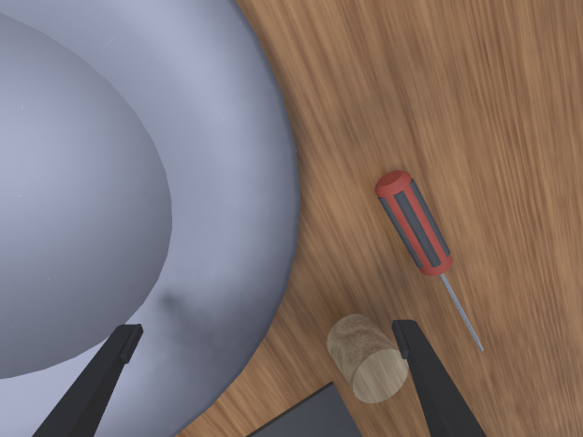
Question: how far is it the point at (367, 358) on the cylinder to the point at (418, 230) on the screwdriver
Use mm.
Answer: 72

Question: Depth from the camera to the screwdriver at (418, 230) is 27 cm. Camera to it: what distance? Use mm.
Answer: 270

